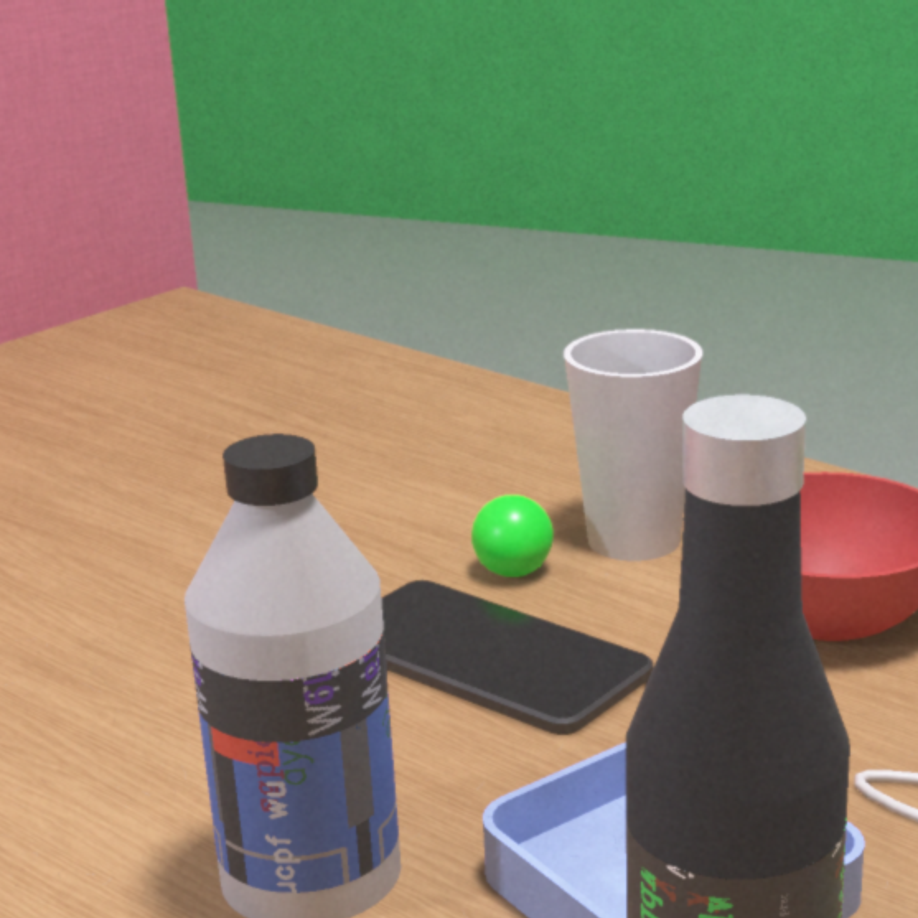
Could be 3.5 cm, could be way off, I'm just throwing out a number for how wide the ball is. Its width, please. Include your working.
Distance ≈ 85.5 cm
Edge pixels: (472, 535), (551, 535)
Apparent size = 551 - 472 = 79 px
Focal length ≈ 1790 px
Physical size = distance * apparent size / focal length = 85.5 * 79 / 1790 = 3.8 cm
